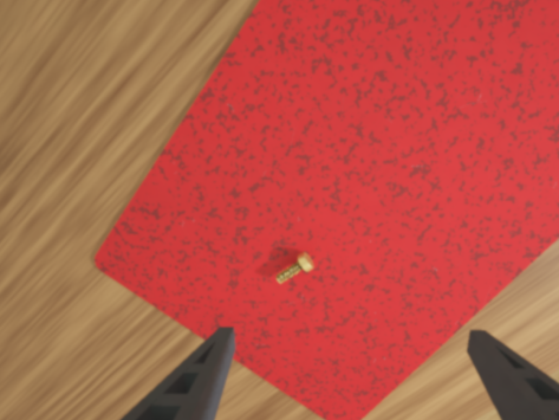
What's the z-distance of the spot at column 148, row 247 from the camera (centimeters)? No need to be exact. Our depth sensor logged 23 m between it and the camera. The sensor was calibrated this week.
23 m can't be right. It looks like about 23 cm.
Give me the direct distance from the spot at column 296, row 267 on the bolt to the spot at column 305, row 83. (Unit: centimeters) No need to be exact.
My estimate is 10 cm.
